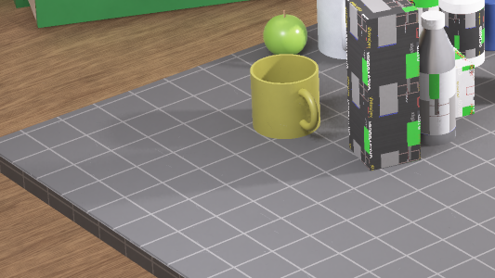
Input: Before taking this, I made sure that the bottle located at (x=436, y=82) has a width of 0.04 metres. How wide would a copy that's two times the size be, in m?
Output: 0.08 metres
